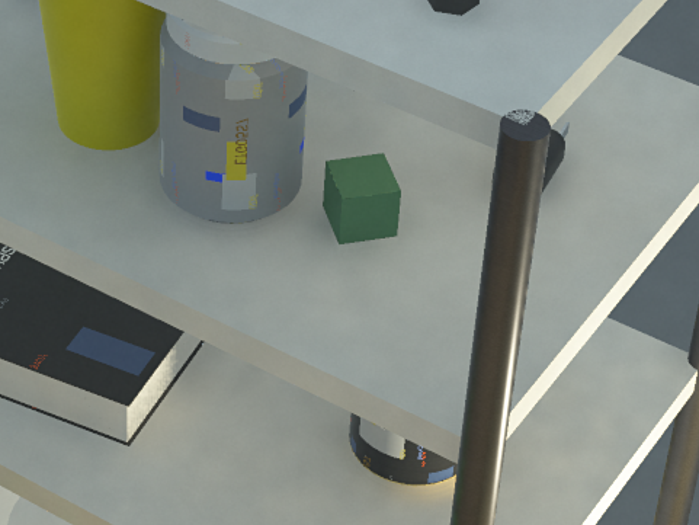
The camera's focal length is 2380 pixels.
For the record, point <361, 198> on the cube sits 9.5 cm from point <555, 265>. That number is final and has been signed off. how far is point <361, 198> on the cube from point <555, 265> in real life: 9.5 cm
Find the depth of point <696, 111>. 119.2 cm
